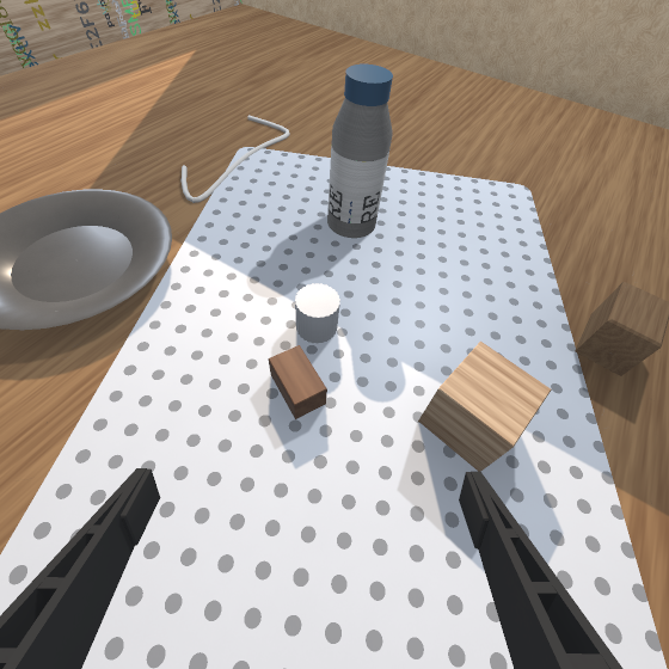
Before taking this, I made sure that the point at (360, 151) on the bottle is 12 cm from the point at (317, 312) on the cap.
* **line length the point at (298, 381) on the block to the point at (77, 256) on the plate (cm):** 20.7
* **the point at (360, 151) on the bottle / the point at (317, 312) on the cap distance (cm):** 12
